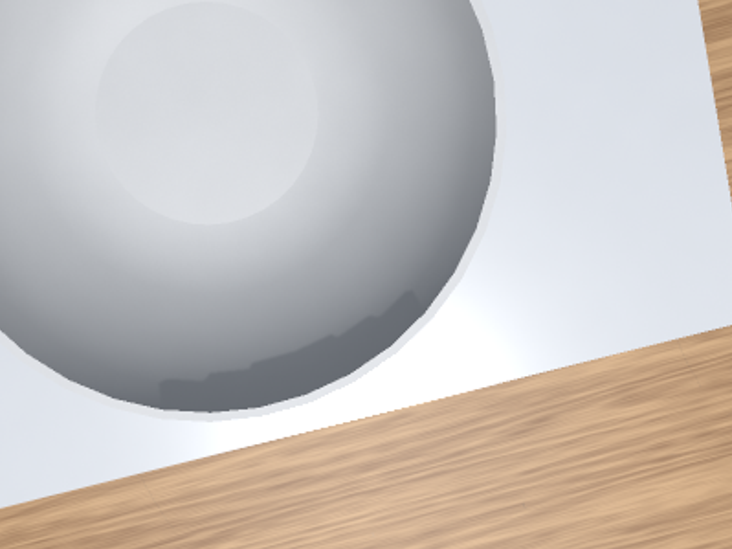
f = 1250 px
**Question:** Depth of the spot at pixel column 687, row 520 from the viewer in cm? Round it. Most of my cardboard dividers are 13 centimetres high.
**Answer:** I'd say 47 centimetres.

